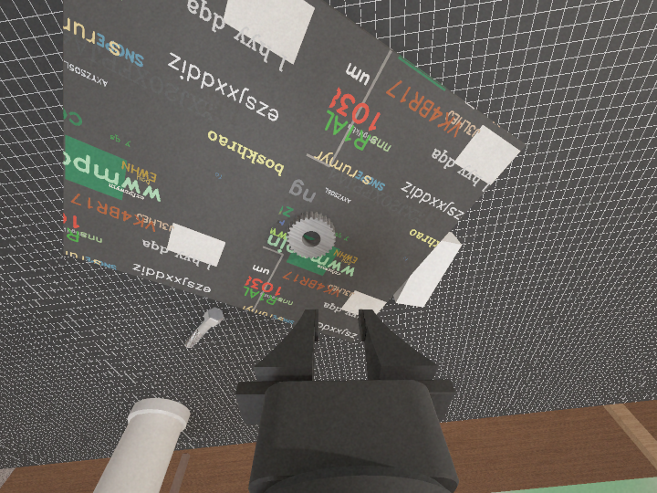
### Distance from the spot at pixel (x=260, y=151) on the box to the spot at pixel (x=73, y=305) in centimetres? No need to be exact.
32 cm

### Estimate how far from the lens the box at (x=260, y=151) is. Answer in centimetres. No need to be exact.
17 cm

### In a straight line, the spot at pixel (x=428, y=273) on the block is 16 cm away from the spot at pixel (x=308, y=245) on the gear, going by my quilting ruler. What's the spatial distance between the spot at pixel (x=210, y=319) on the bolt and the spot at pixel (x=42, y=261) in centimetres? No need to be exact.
19 cm

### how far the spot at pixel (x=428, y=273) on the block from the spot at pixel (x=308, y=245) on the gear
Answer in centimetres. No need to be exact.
16 cm

